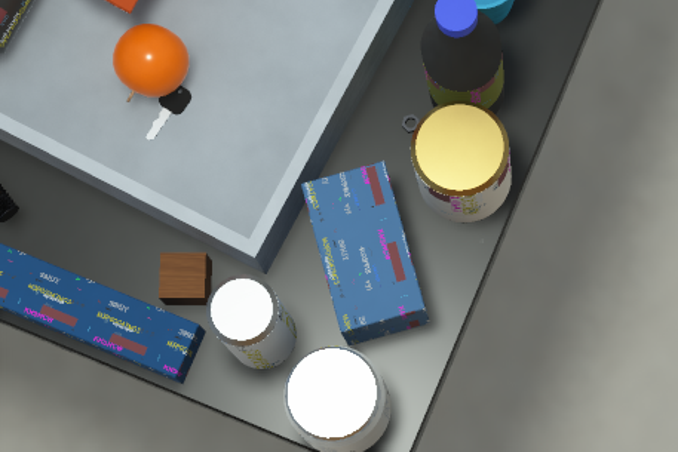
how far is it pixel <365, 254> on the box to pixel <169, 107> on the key 0.7 ft
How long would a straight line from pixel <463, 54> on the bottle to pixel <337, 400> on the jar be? 0.9 ft
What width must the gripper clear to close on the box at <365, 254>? 0.2 ft
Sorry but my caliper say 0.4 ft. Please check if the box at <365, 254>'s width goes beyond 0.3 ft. yes
